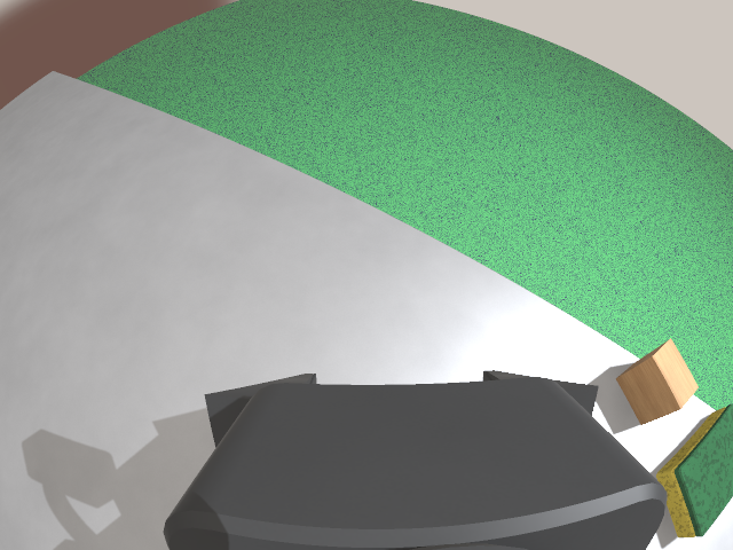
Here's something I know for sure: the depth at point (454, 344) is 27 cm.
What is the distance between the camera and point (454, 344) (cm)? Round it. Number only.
27
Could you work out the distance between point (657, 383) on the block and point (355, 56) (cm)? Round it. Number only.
363
